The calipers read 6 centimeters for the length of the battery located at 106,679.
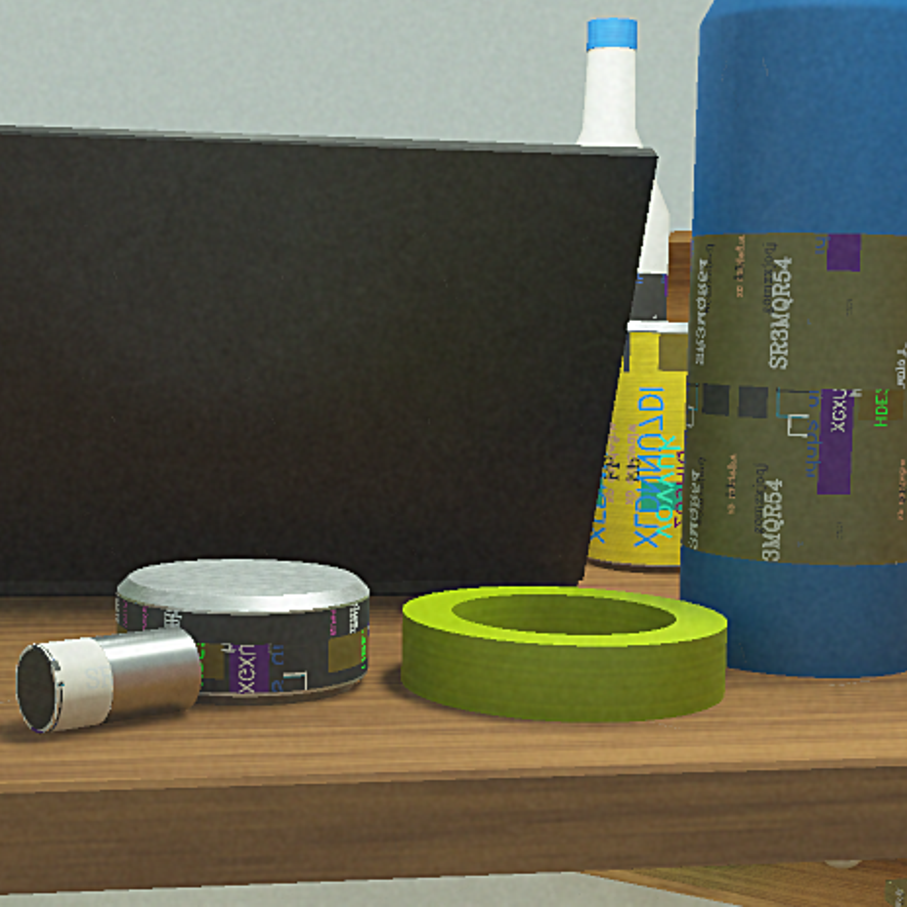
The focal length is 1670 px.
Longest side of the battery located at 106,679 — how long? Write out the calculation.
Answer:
True size: about 6.0 cm (your figure)
So the length is 6.0 cm.
